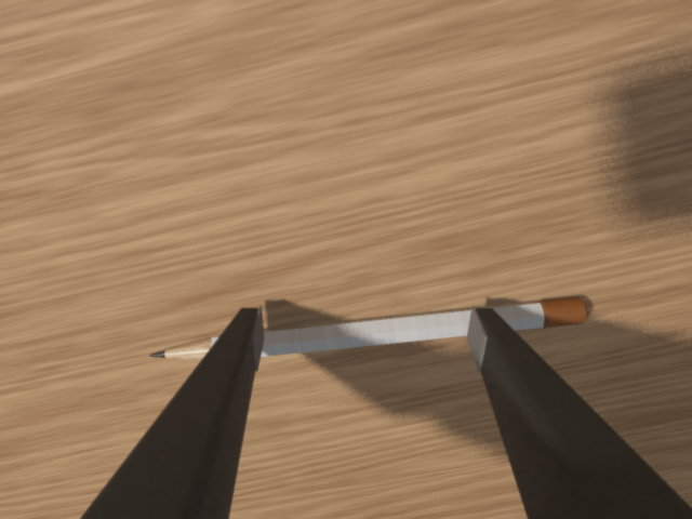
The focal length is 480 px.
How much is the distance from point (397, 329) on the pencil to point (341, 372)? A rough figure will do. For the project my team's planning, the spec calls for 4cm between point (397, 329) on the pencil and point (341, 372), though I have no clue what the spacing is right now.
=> 3cm
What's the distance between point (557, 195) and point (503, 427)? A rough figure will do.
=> 7cm
